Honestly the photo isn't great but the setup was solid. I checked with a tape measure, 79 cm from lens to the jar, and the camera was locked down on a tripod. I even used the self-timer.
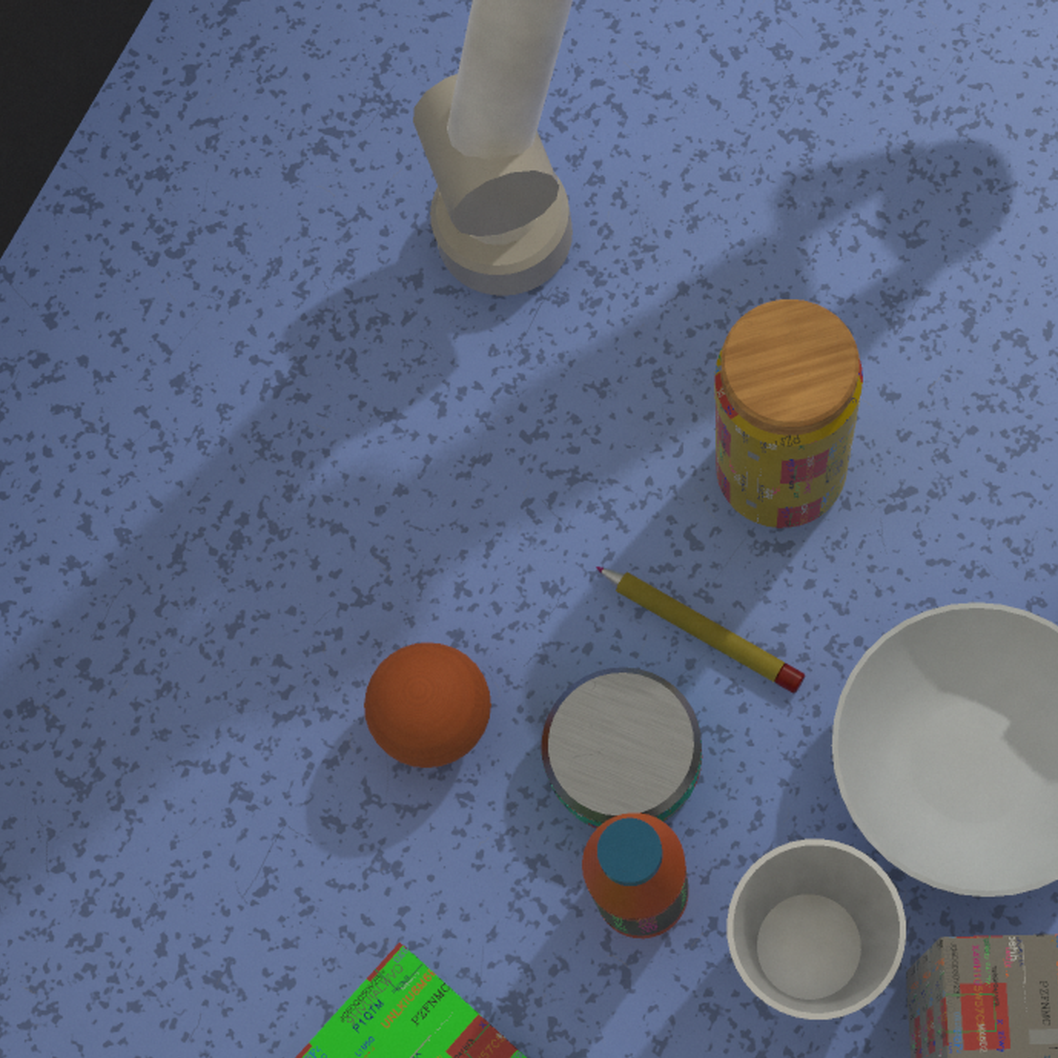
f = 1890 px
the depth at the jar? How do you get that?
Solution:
Depth ≈ 79.0 cm (your figure)
So the depth is 79.0 cm.
